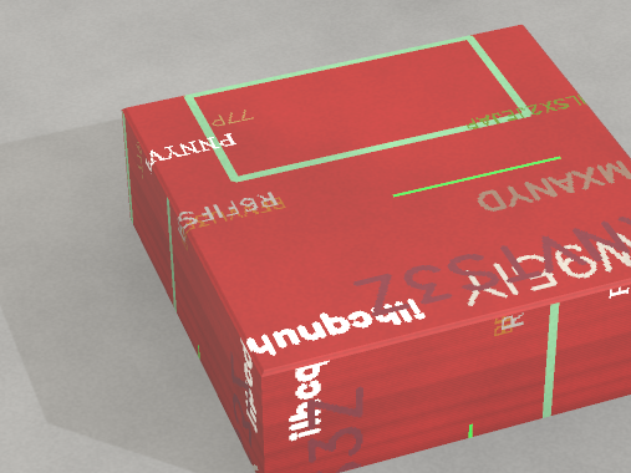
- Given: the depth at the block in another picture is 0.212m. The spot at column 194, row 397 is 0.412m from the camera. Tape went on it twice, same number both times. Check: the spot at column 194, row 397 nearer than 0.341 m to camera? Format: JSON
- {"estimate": false}
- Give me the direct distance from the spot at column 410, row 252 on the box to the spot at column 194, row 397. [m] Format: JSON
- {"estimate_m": 0.049}
